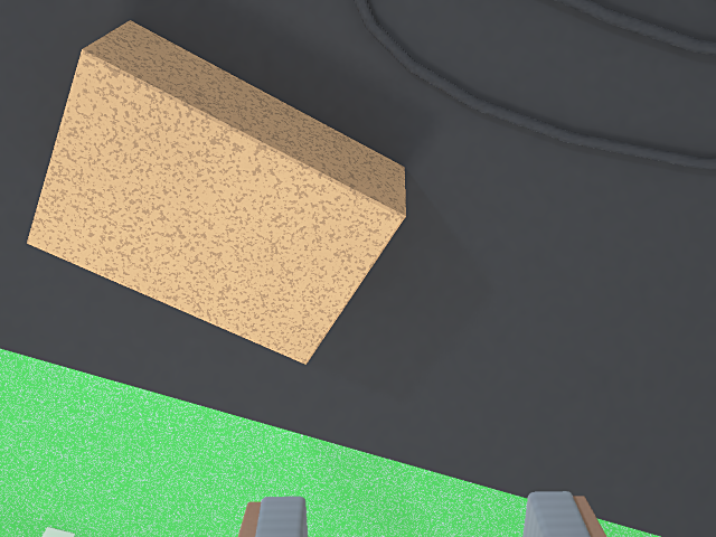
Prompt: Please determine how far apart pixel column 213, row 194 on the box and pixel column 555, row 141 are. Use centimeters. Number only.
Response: 11.7

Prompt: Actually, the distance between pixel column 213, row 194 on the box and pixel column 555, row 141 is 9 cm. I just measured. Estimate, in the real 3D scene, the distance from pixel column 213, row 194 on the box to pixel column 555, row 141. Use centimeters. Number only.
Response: 9

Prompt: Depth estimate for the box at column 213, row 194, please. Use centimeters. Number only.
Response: 14.6

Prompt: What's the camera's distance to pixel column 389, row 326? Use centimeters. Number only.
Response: 20.2

